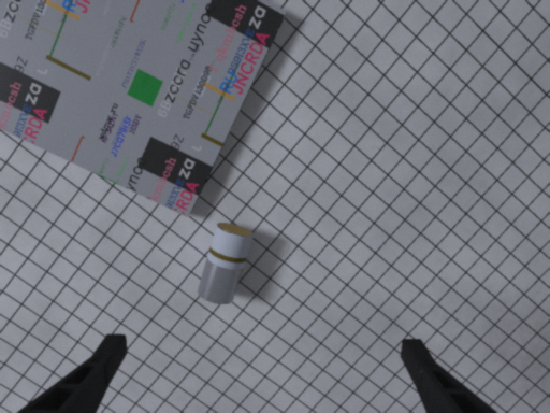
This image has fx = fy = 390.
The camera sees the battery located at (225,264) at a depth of 259mm.
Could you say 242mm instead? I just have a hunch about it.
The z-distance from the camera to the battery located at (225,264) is 259mm.
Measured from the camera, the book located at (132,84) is 250mm away.
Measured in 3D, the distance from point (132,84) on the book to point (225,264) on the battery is 129mm.
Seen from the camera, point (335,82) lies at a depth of 265mm.
